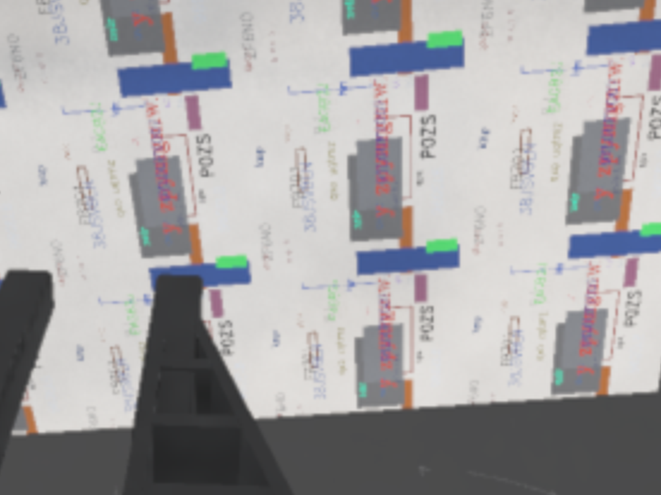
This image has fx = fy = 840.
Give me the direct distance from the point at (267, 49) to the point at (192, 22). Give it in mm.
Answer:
21 mm
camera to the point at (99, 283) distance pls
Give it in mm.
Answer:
250 mm
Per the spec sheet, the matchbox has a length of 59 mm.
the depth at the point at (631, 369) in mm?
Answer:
284 mm
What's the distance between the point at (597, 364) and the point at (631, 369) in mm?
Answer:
11 mm
